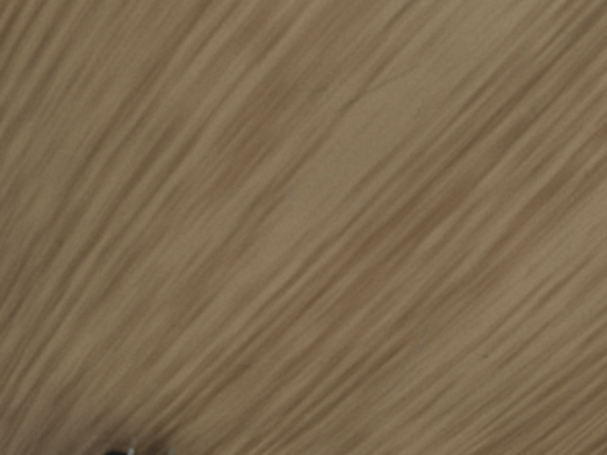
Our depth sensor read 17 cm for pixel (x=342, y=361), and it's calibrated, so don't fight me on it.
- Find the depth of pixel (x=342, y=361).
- 17 cm.
